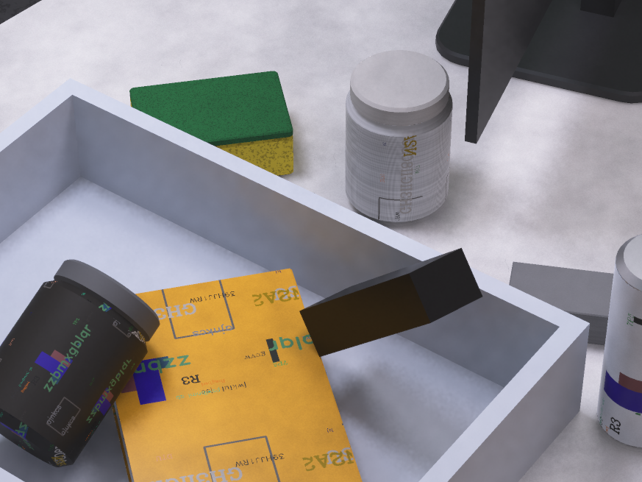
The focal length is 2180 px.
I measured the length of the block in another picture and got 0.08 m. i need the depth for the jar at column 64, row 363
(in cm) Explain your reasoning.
Physical size ≈ 11.3 cm
Edge pixels: (11, 441), (118, 281)
Size in the image = sqrt((118 - 11)^2 + (441 - 281)^2) = 192 px
Depth = focal length * physical size / size in the image = 2180 * 11.3 / 192 = 128.3 cm
